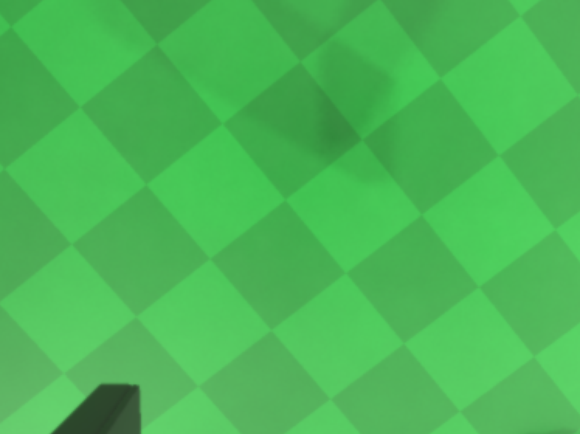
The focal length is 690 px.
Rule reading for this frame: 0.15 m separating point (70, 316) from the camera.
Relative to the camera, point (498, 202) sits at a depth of 0.14 m.
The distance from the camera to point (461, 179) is 0.14 m.
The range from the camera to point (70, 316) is 0.15 m.
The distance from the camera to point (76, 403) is 0.15 m.
